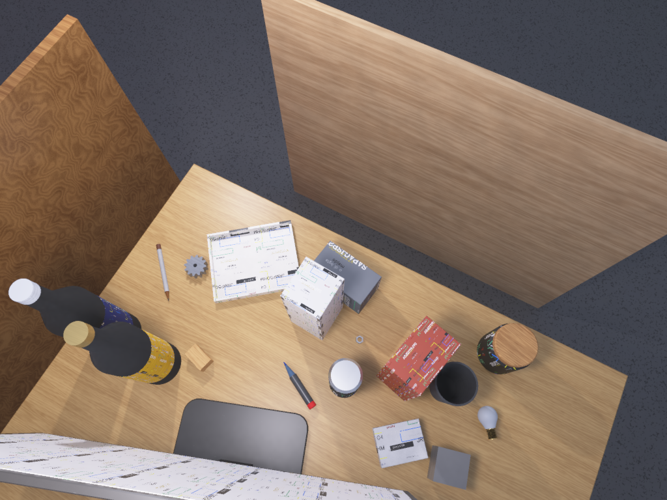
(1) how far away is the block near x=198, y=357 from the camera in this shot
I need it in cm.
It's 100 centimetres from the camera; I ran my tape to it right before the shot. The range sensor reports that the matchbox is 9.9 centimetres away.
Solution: 100 cm
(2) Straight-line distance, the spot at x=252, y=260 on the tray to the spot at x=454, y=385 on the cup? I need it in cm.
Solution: 51.9 cm
